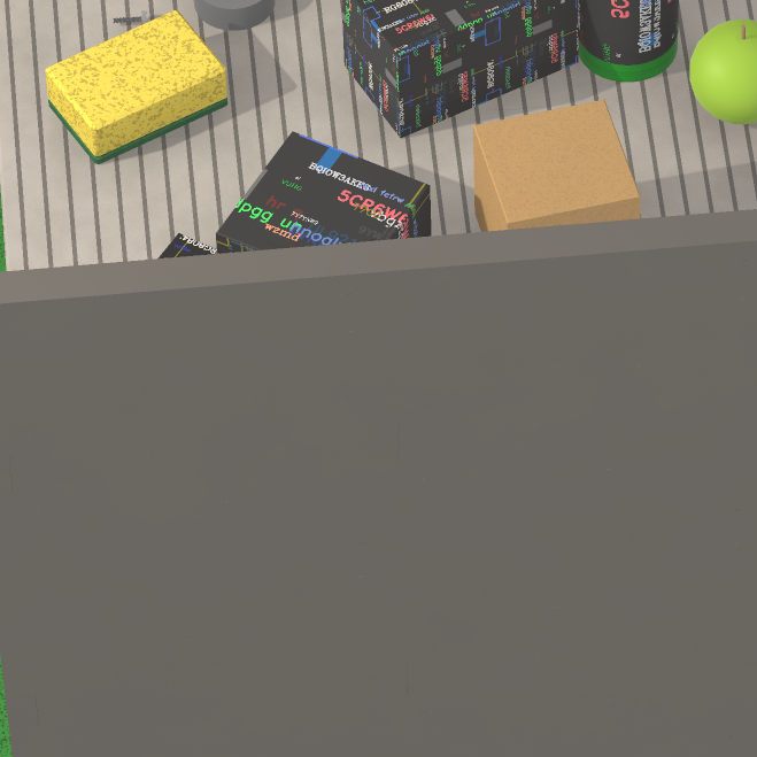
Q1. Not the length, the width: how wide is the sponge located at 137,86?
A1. about 0.2 feet

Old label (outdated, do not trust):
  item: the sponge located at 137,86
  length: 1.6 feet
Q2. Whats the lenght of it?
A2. about 0.3 feet

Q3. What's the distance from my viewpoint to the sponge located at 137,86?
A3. about 12.3 feet

